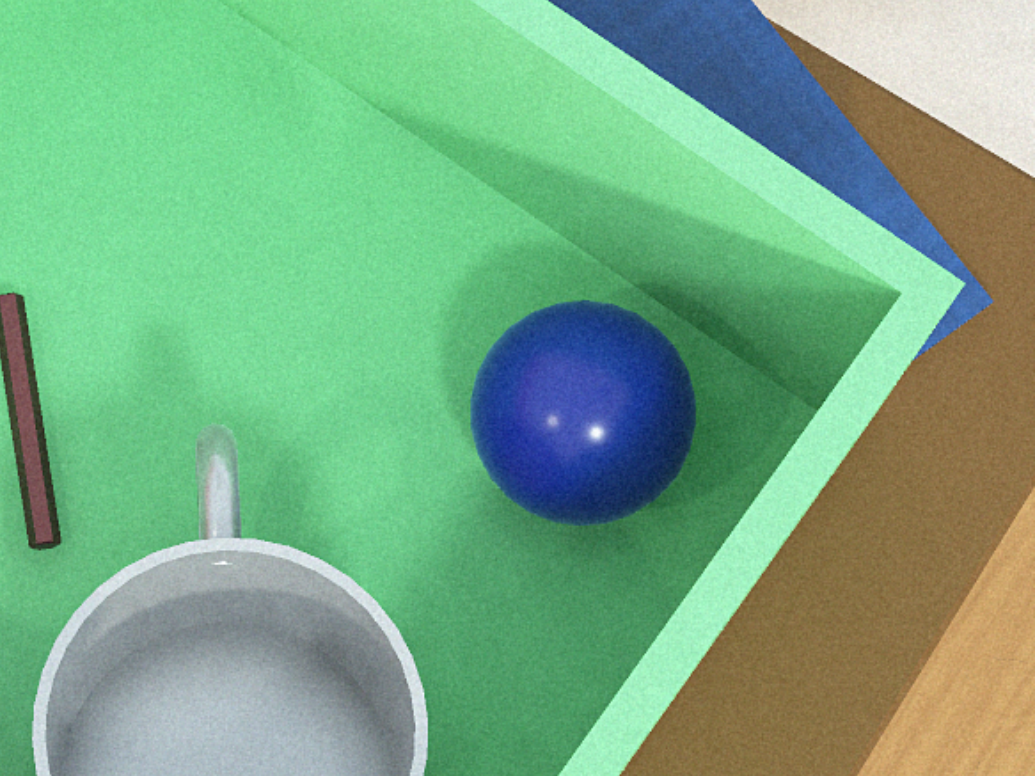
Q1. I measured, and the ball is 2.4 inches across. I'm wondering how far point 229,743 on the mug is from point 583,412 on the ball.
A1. 5.4 inches.

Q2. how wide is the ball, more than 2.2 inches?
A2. Yes.

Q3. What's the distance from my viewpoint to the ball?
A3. 41.6 inches.

